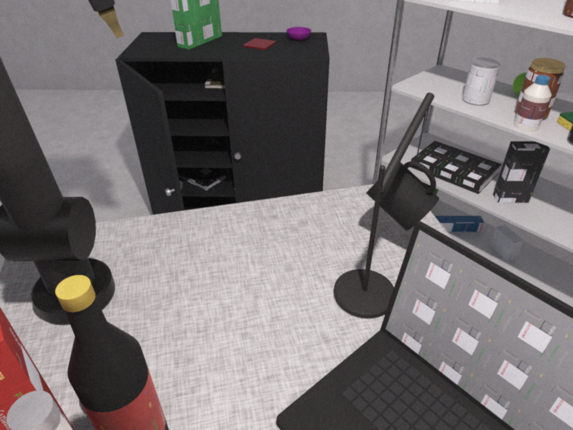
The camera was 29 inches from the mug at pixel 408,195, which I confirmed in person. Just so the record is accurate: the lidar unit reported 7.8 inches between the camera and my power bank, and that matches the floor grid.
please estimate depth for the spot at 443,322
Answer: The depth is 23 inches.
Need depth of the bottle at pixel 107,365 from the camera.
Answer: It's 16 inches away.
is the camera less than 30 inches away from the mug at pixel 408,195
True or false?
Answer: True
